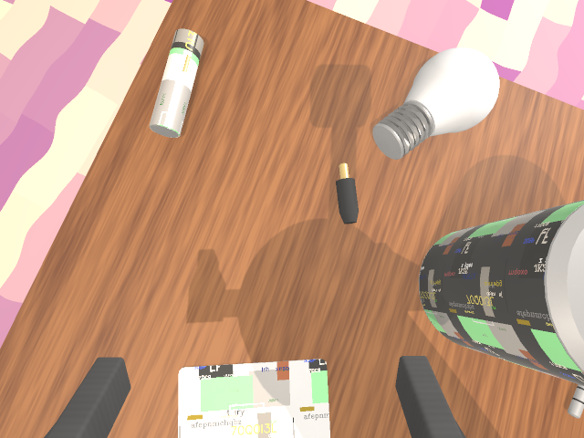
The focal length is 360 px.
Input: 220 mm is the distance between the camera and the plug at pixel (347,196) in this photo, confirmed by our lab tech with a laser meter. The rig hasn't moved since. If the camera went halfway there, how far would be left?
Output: Going by the figure you gave, it's 110 mm.
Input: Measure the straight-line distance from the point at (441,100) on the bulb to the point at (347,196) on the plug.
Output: It comes to 75 mm.
